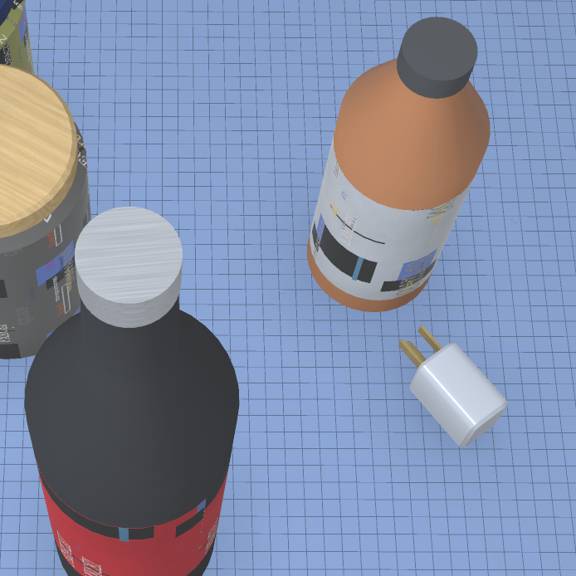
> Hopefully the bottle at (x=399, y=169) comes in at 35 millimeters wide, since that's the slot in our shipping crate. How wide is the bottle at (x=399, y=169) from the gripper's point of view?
63 millimeters
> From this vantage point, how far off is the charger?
659 millimeters
